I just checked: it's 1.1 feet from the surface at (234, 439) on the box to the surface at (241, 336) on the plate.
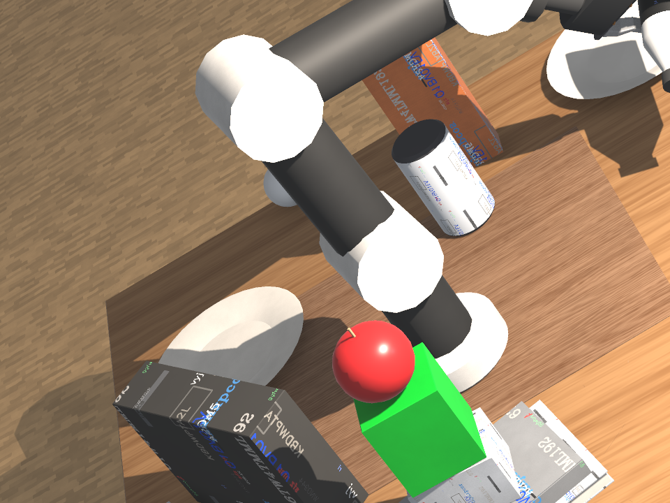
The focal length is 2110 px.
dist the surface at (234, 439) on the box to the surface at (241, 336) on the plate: 1.1 feet
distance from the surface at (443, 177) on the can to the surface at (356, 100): 4.9 feet
